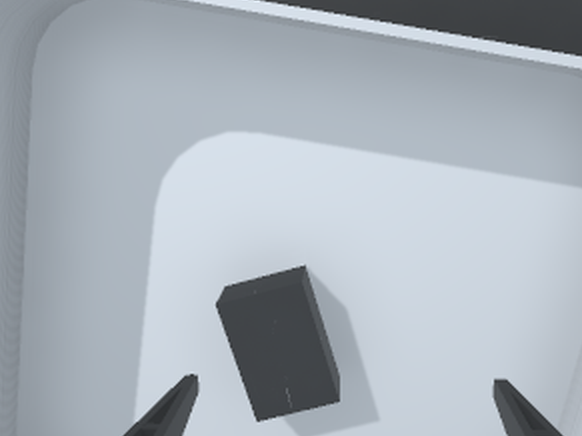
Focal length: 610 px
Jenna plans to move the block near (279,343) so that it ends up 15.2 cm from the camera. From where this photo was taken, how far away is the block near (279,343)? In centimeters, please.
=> 28.1 cm
